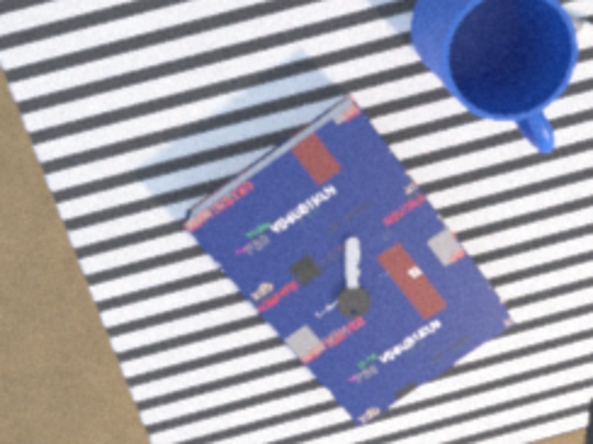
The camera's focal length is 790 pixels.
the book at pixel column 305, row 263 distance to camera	19 inches
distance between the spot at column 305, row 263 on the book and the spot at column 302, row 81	4.3 inches
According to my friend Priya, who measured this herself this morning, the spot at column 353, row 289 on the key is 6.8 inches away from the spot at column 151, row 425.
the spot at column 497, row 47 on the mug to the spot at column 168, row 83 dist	7.6 inches
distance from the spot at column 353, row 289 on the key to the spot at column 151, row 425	6.8 inches
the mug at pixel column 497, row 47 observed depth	17.8 inches
